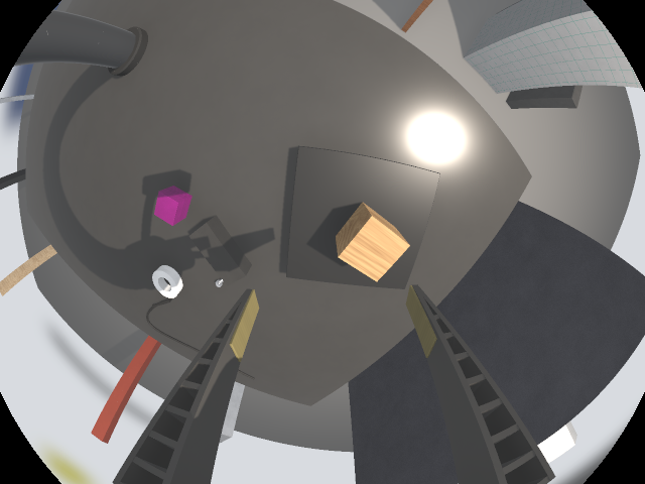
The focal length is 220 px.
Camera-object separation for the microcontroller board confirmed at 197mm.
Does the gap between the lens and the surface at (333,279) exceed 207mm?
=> Yes.
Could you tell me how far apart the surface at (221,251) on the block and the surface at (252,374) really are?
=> About 359mm apart.
